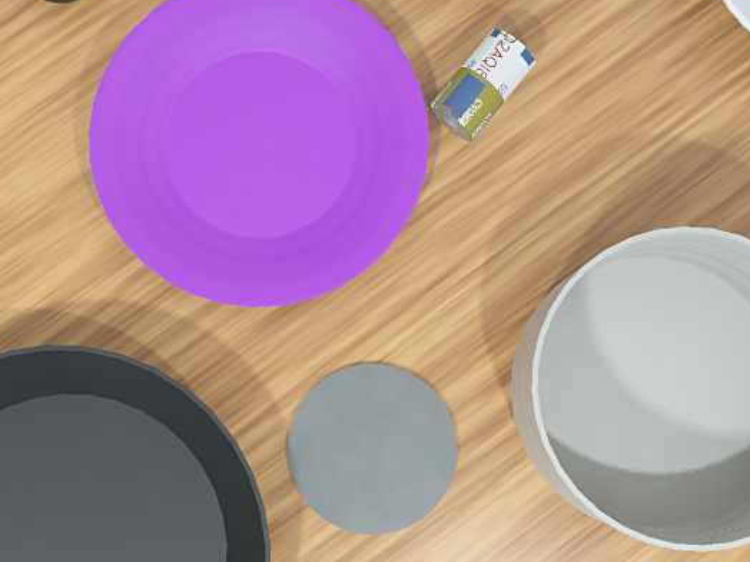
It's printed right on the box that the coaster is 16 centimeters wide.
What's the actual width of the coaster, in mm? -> 160 mm
